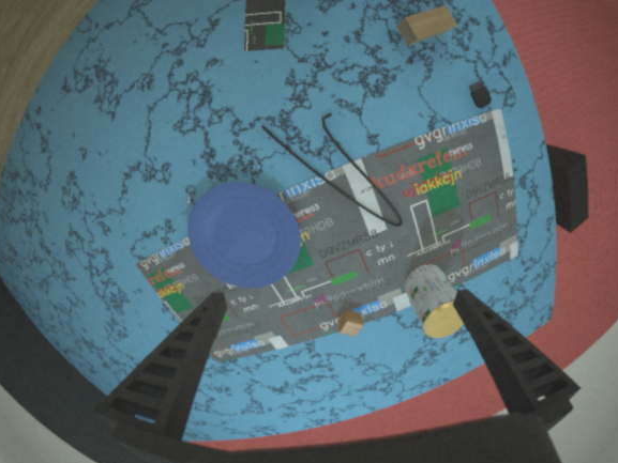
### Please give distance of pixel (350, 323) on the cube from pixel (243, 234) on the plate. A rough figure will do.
roughly 0.23 m

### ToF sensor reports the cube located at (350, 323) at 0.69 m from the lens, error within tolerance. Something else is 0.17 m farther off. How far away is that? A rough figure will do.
0.86 m

